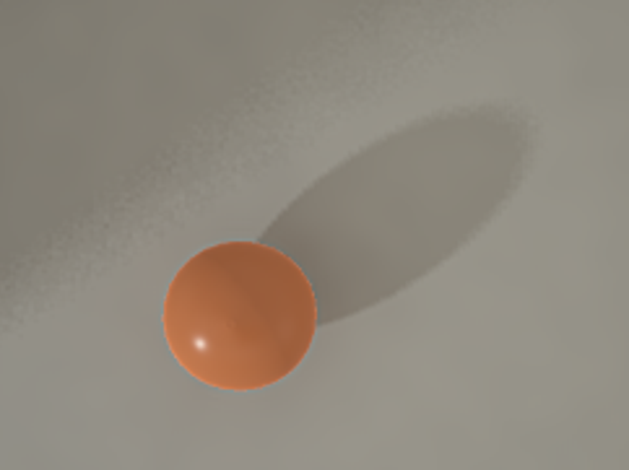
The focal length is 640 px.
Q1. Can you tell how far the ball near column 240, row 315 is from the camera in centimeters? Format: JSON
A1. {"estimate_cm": 16.4}

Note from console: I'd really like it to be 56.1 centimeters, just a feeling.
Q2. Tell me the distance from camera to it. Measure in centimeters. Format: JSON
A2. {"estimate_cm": 16.4}

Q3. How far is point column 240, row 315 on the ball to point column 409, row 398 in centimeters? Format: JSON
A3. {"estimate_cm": 7.3}

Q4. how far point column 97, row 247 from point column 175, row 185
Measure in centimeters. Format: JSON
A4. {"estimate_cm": 3.1}

